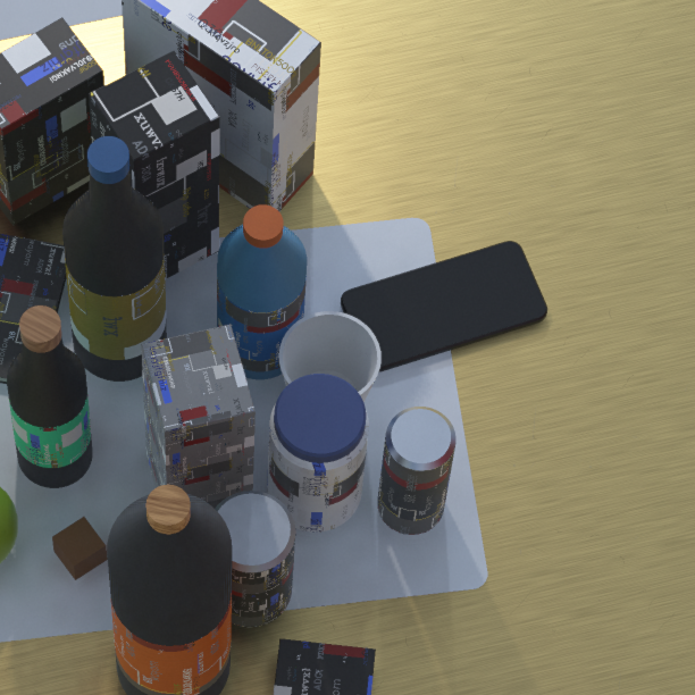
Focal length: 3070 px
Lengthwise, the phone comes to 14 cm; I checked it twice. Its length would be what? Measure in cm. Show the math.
Real span: about 14.0 cm (from the question)
No estimate is needed, so the answer is 14.0 cm.
